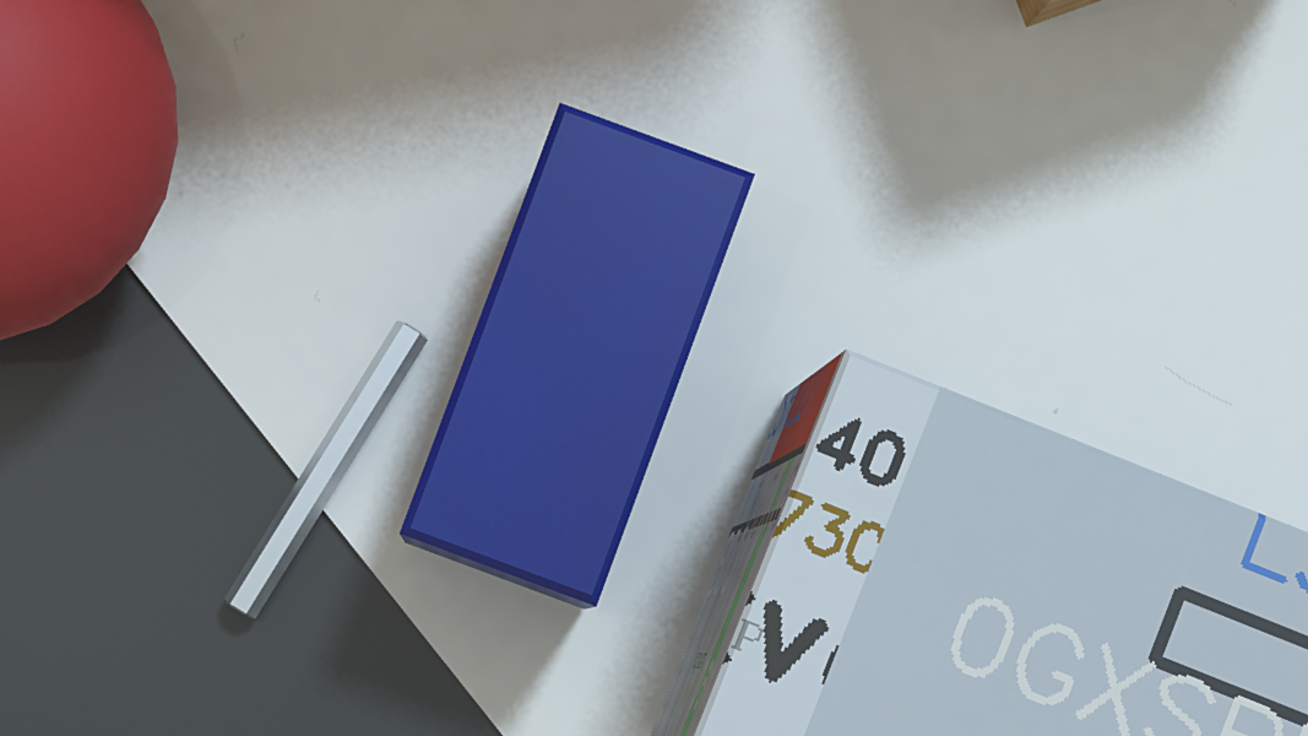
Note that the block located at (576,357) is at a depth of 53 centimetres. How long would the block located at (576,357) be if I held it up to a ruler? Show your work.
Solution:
Depth: about 53.0 cm, as given
Edge pixels: (496, 575), (657, 138)
Size in pixels = sqrt((657 - 496)^2 + (575 - 138)^2) = 466 px
Focal length: about 2550 px
Actual size = depth * size in pixels / focal length = 53.0 * 466 / 2550 = 9.7 cm
